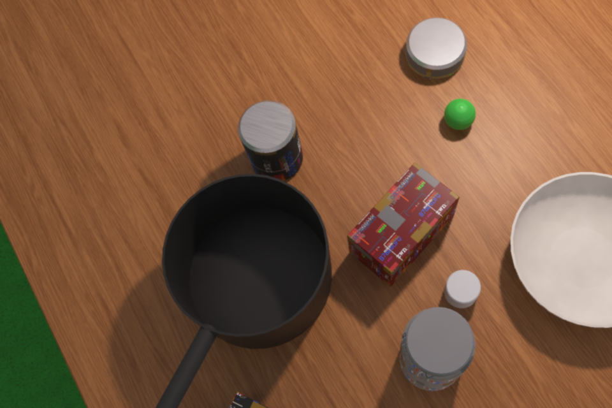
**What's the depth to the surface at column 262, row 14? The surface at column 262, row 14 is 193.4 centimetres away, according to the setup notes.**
193.4 centimetres

